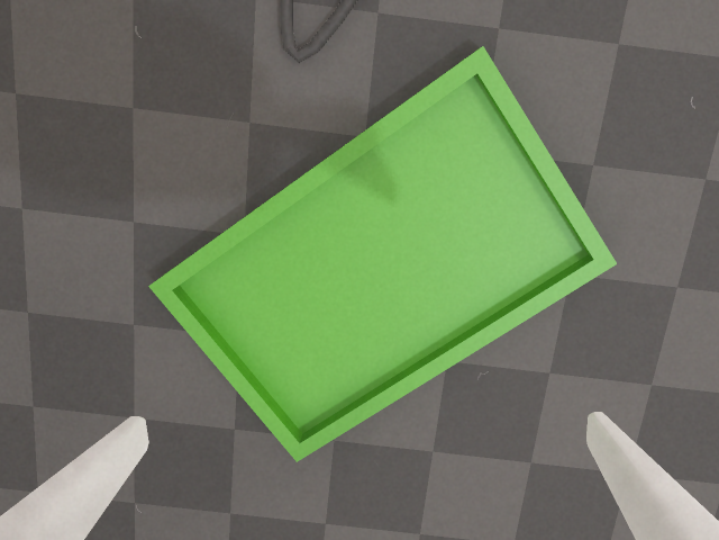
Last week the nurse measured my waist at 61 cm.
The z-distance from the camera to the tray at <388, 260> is 26.1 cm.
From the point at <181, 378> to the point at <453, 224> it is 14.5 cm.
